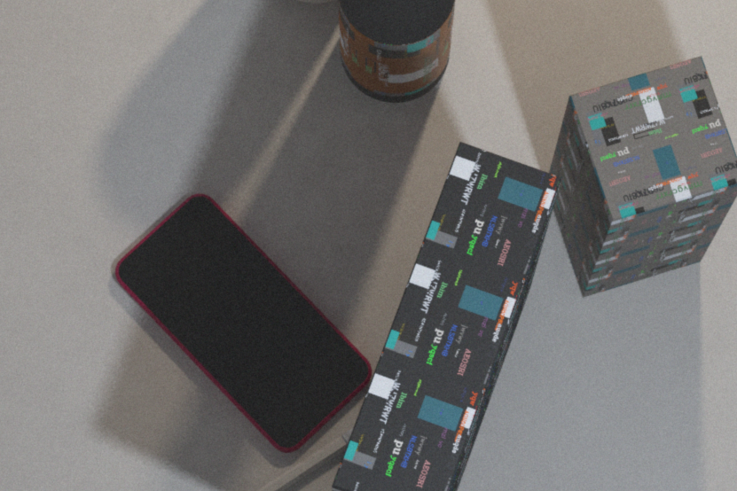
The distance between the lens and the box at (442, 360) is 1.37 meters.
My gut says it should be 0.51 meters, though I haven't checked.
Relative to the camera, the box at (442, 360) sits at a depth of 1.37 meters.
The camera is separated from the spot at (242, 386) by 1.64 meters.
